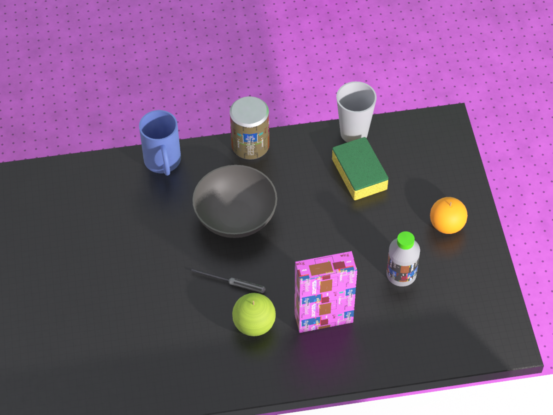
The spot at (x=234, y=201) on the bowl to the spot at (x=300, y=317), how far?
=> approximately 0.31 m
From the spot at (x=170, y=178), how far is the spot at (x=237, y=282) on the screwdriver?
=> approximately 0.28 m
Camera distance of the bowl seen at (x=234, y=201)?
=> approximately 2.61 m
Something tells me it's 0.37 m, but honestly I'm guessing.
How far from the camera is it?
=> approximately 2.61 m
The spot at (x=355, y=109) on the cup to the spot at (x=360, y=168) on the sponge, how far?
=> approximately 0.14 m
